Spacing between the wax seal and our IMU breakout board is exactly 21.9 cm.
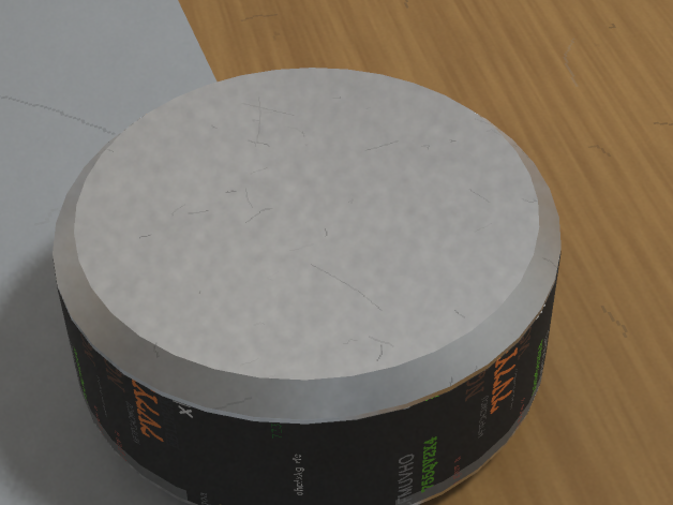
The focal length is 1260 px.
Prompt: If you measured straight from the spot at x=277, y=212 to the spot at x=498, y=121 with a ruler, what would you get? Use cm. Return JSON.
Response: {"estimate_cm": 9}

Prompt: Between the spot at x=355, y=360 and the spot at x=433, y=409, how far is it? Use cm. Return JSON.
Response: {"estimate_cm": 1.4}

